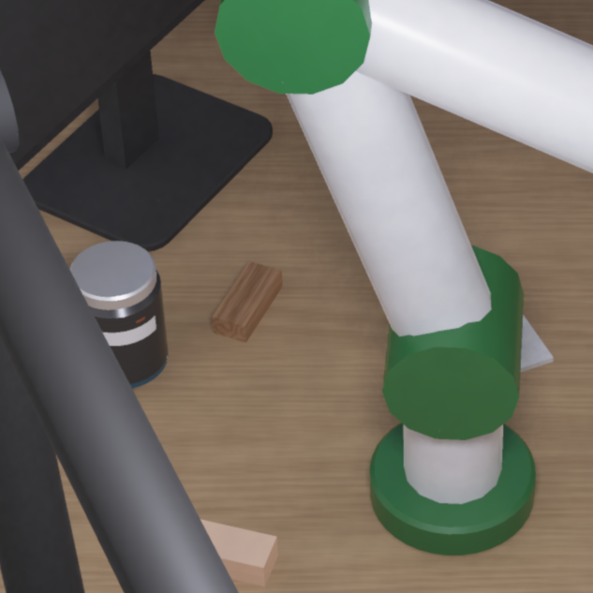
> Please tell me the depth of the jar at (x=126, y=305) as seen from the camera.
2 m.
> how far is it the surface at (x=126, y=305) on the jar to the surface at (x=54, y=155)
0.34 m.
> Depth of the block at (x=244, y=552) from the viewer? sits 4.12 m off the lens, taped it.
4.12 m.
